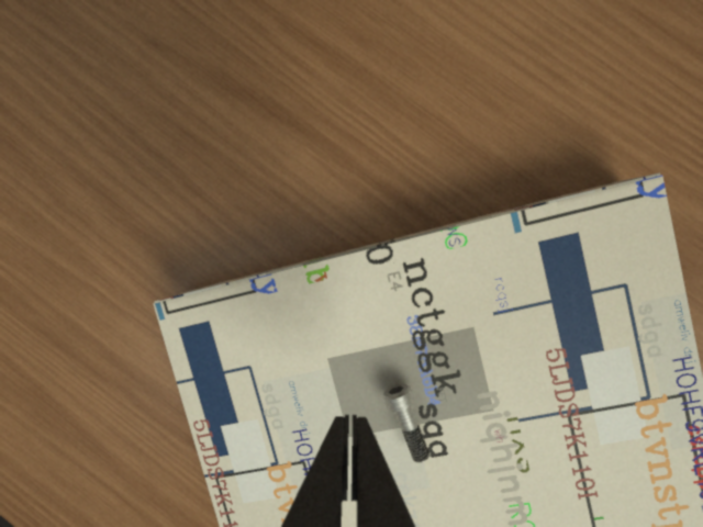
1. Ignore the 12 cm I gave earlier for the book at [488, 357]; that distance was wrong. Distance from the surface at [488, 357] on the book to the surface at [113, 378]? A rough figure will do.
20 cm
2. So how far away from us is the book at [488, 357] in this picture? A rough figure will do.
16 cm
